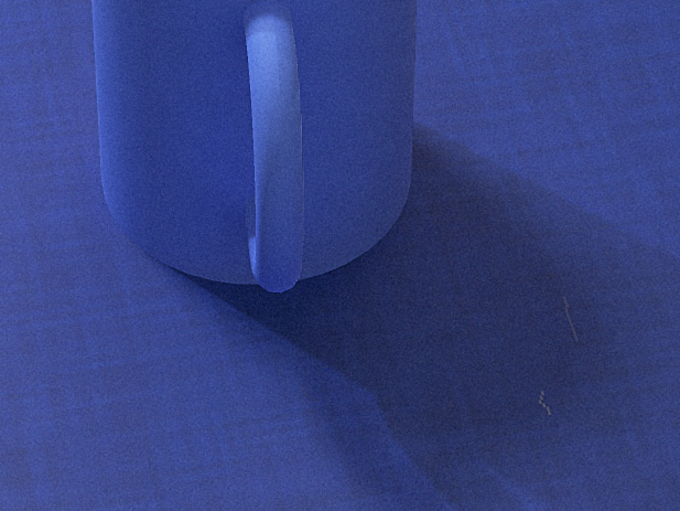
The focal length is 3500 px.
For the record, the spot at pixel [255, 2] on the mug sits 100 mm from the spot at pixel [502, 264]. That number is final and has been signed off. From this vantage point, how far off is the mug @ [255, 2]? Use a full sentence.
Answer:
In camera coordinates, the mug @ [255, 2] has a depth of 709 mm.
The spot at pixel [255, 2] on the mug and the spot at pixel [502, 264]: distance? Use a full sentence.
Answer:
In the real scene, the spot at pixel [255, 2] on the mug and the spot at pixel [502, 264] are separated by 100 mm, point to point.
